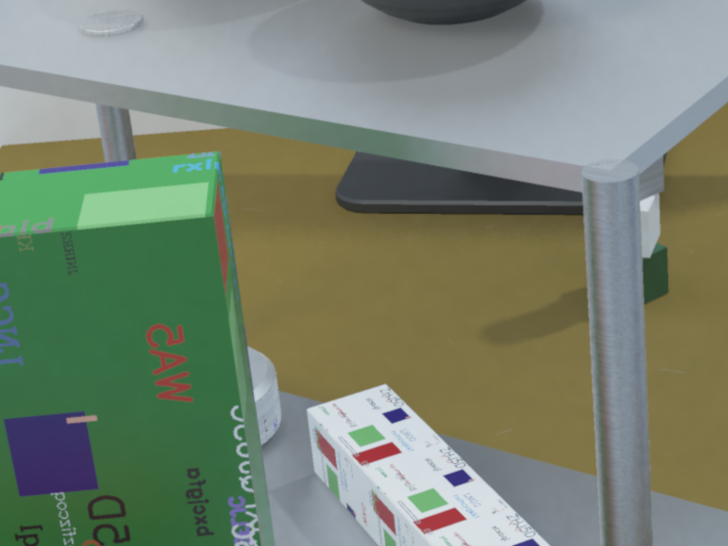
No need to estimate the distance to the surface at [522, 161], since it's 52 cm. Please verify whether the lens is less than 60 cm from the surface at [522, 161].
Yes.
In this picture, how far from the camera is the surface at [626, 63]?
The camera is 57 cm from the surface at [626, 63].
